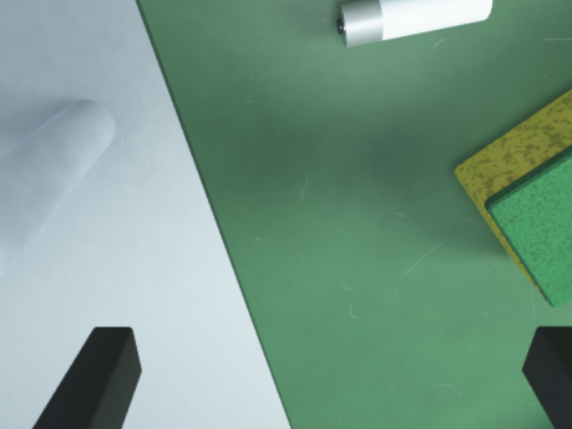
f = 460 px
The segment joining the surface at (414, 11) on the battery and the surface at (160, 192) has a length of 0.779 m.
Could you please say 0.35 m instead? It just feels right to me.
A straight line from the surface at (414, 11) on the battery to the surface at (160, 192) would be 0.779 m long.
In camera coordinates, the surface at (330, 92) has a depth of 0.178 m.
